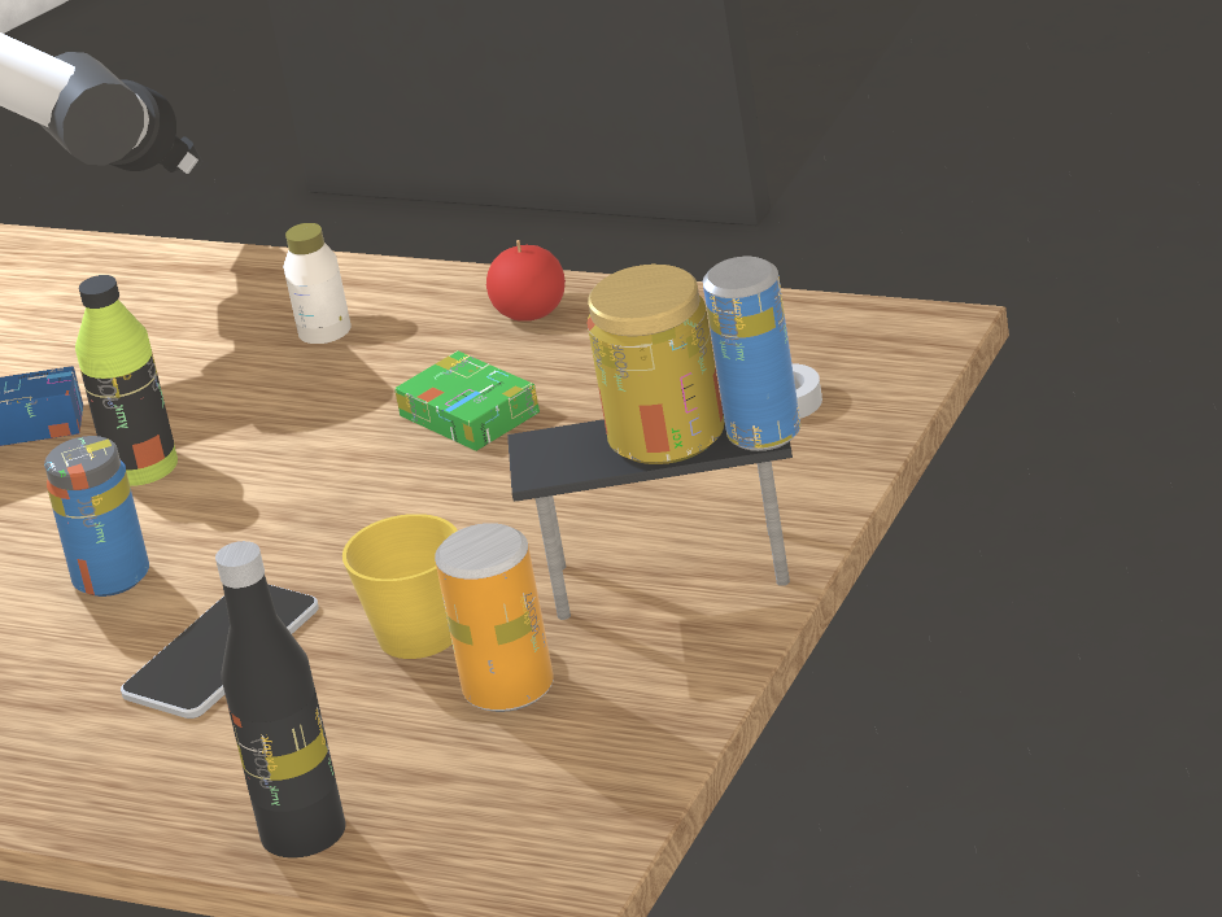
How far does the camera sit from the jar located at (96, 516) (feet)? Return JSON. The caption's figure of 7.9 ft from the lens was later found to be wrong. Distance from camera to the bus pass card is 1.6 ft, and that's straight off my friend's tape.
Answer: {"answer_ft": 10.1}
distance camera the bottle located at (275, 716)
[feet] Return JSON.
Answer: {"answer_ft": 9}
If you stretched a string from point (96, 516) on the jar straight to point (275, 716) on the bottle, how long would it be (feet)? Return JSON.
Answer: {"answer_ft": 1.3}
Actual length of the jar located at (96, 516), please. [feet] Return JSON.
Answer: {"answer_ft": 0.4}
